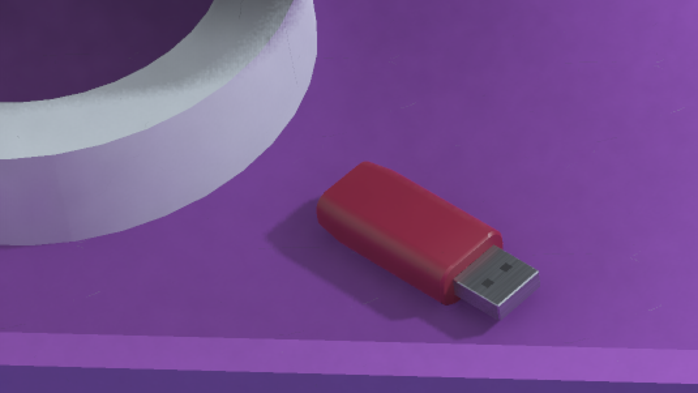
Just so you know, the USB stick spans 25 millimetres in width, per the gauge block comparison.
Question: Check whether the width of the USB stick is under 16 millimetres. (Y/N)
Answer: N

